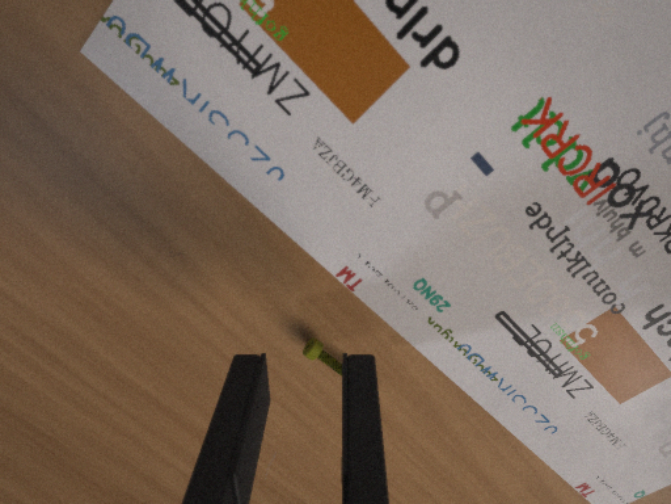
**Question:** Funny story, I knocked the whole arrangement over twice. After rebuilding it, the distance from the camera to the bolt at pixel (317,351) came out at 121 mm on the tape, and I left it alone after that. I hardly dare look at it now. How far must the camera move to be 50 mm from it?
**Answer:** 71 mm

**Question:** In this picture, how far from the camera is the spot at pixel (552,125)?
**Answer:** 96 mm

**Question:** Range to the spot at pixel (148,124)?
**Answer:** 100 mm

